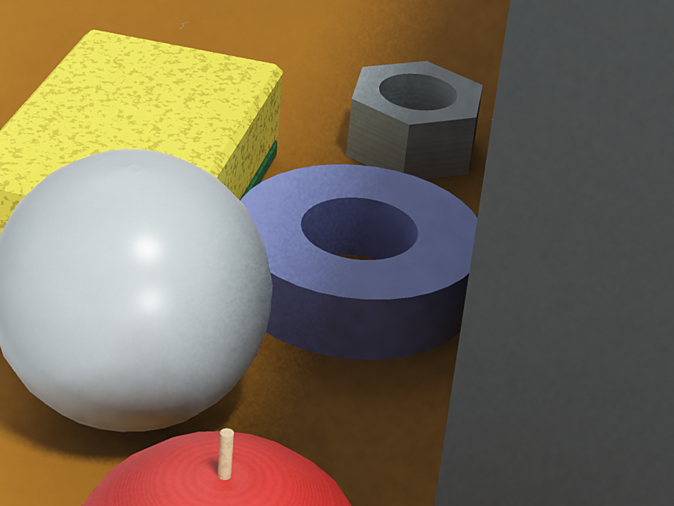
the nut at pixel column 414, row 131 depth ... 52.6 cm.
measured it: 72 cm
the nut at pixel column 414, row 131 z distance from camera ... 72 cm.
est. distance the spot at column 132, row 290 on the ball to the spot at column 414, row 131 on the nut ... 22.6 cm.
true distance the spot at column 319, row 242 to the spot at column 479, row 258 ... 28.3 cm.
